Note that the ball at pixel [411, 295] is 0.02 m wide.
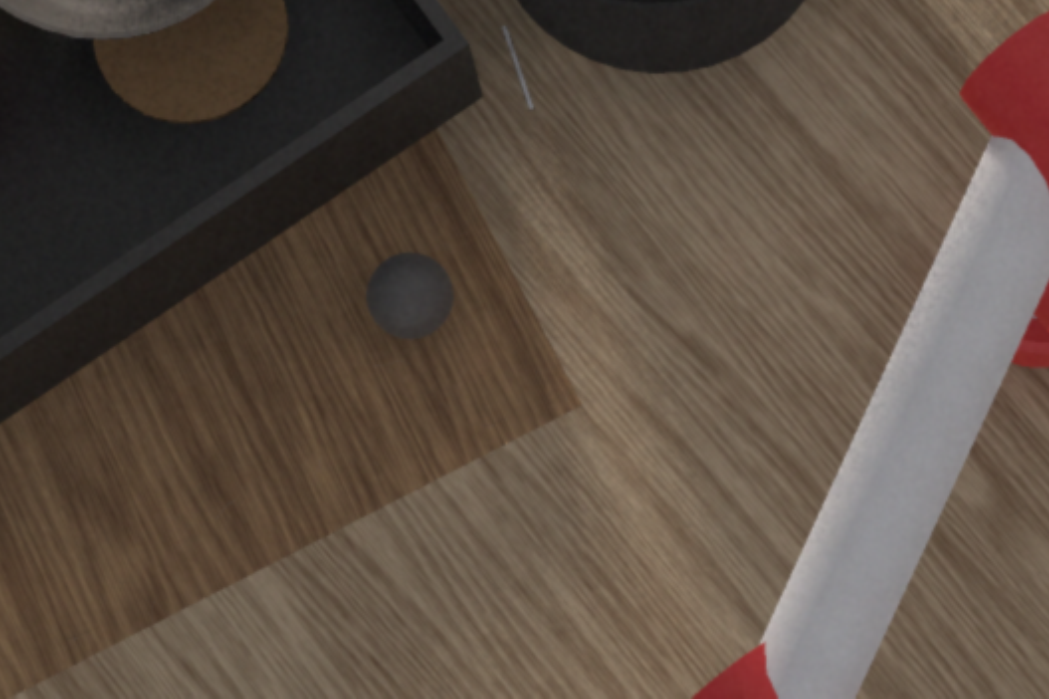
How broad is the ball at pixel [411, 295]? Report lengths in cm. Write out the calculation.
Real size ≈ 2.0 cm (from the question)
No estimate is needed, so the answer is 2.0 cm.
